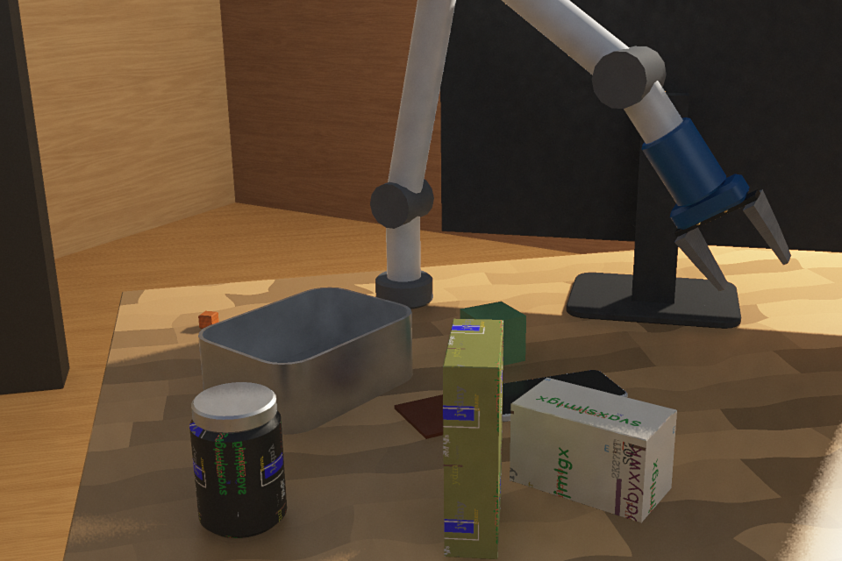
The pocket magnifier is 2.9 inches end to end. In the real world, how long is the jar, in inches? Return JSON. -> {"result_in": 4.9}
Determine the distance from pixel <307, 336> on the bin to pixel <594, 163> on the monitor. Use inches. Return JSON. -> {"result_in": 17.2}
